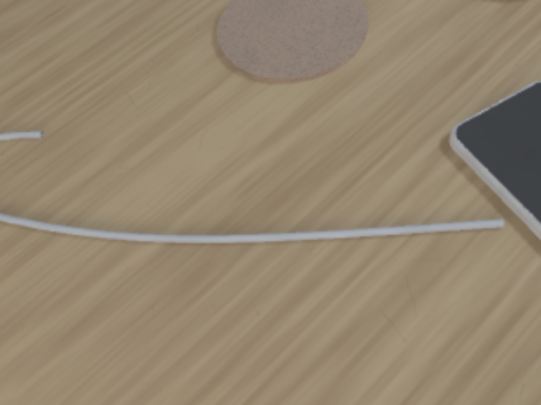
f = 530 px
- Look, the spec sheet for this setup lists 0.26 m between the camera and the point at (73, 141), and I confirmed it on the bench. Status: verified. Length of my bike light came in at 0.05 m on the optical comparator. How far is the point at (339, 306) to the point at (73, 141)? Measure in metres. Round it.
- Approximately 0.15 m
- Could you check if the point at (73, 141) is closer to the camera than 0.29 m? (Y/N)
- Y
